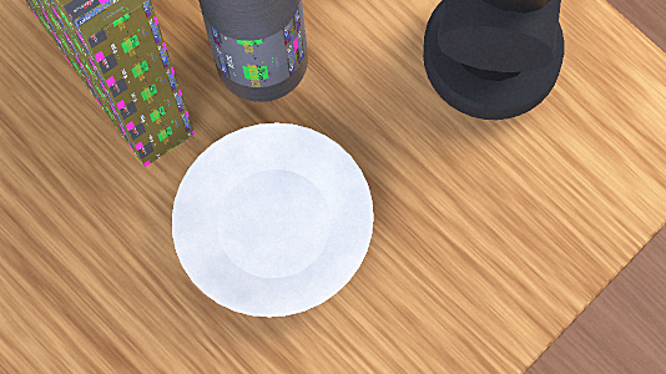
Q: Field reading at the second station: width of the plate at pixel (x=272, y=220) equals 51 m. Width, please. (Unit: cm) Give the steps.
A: 51 m can't be right, so I'll go by the picture.
Depth ≈ 146.1 cm
Edge pixels: (172, 220), (372, 220)
Apparent size = 372 - 172 = 200 px
Focal length ≈ 1610 px
Actual size = depth * apparent size / focal length = 146.1 * 200 / 1610 = 18.1 cm
